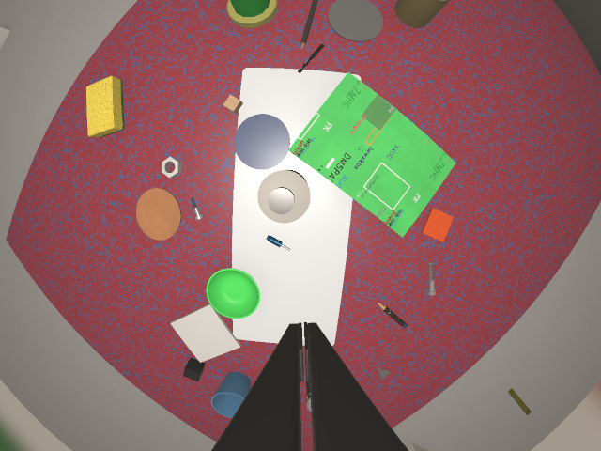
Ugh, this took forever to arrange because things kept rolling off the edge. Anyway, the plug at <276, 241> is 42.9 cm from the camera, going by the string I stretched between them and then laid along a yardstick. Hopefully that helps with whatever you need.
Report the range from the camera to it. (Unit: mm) 429
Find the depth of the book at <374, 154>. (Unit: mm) 394
